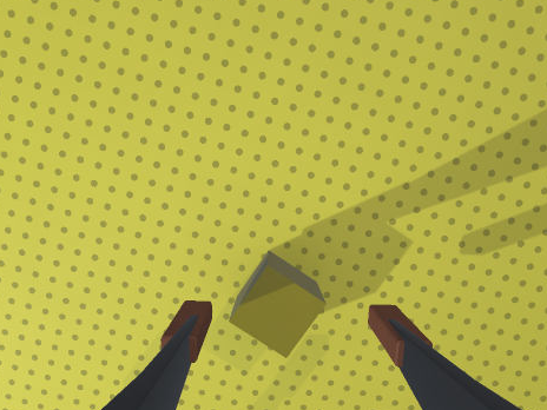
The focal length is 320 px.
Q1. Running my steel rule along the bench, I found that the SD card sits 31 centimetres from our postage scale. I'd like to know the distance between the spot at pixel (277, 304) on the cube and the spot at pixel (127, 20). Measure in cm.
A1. 13.7 cm

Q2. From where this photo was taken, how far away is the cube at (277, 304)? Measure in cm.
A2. 12.2 cm

